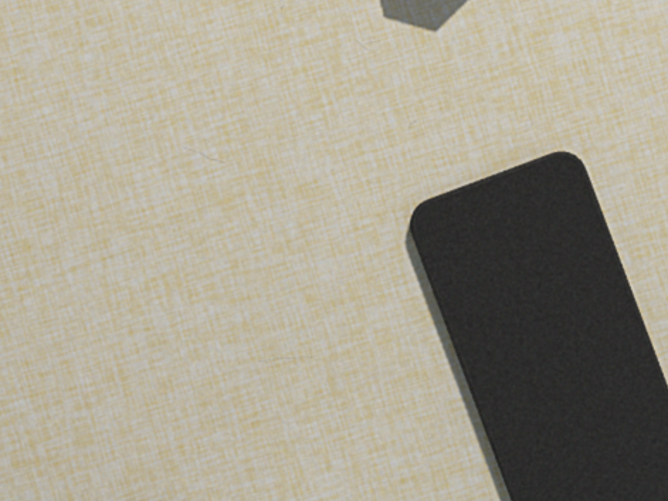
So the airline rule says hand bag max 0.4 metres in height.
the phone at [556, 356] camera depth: 1.3 metres
